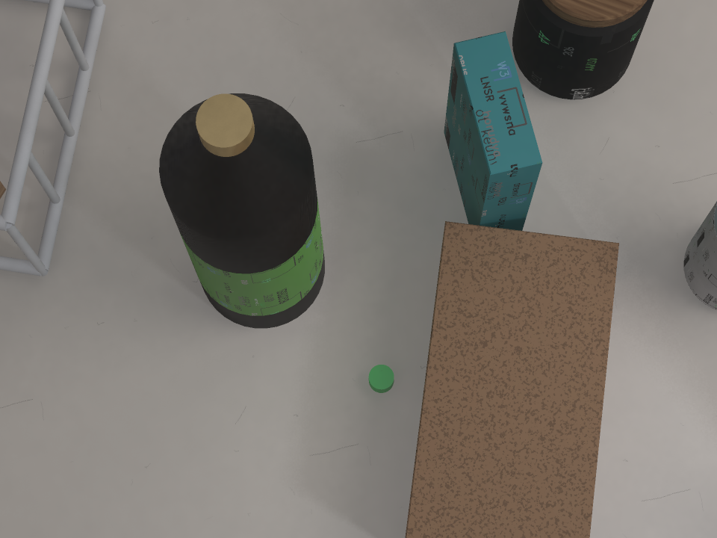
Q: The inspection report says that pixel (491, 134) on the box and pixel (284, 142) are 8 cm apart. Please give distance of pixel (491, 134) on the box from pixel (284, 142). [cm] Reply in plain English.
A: It comes to 8 cm.
